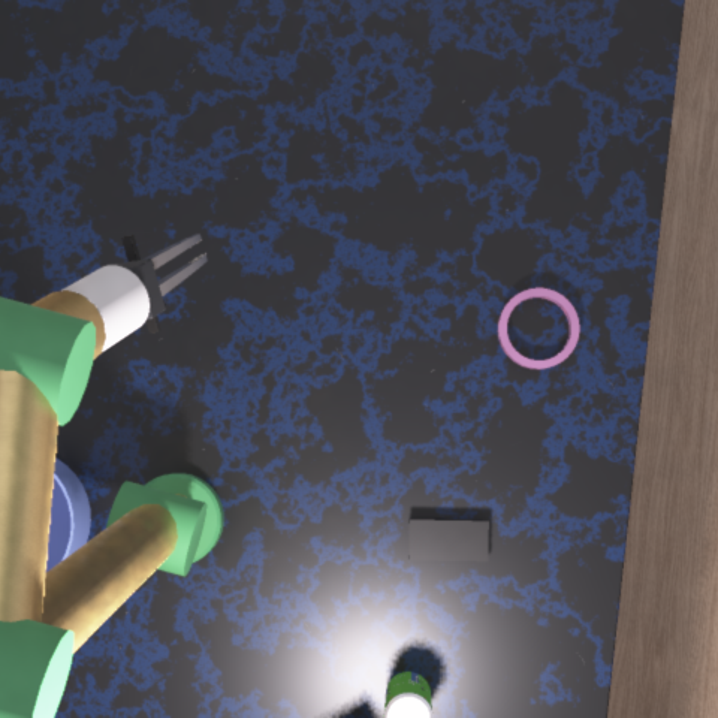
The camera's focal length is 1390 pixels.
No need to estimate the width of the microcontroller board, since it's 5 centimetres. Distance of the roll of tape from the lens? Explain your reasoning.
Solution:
Actual span ≈ 9.4 cm
Opposite edges: (498, 329), (578, 329)
Span in the image = 578 - 498 = 80 px
Depth = focal length · actual span / span in the image = 1390 · 9.4 / 80 = 163.3 cm
